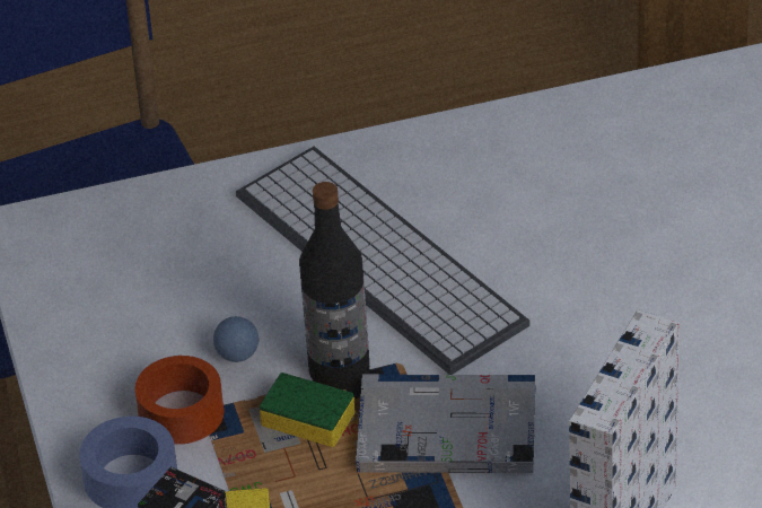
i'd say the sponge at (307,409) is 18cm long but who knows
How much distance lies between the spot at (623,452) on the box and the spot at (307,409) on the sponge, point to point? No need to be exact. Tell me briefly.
Estimated: 48cm.
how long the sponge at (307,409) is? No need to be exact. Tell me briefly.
I make the sponge at (307,409) about 11cm.
